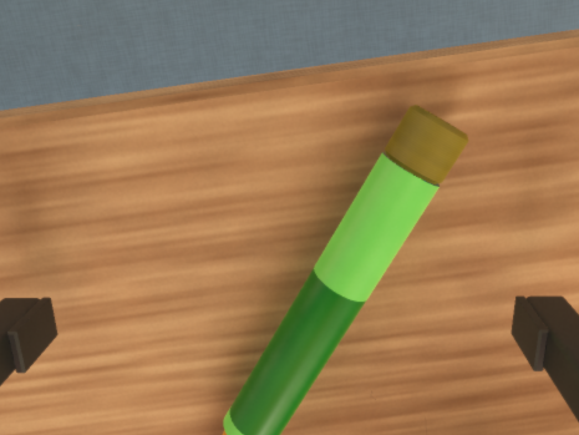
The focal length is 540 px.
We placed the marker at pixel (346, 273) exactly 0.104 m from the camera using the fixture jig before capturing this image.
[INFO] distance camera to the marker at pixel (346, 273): 0.104 m.
